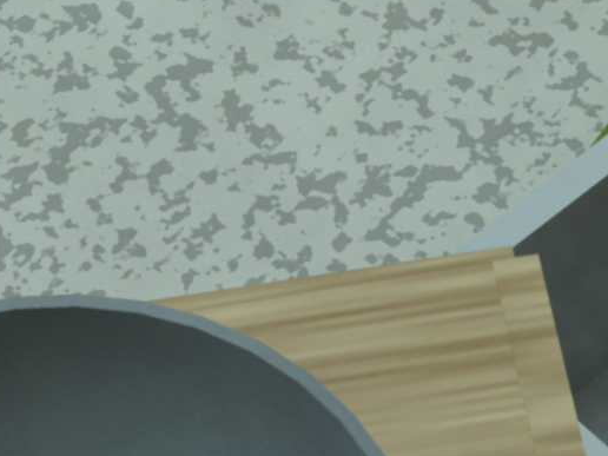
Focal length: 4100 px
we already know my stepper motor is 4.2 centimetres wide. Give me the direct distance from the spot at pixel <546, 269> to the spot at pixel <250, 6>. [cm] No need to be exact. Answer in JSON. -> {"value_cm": 23}
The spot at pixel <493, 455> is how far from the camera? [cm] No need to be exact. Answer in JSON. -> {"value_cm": 84}
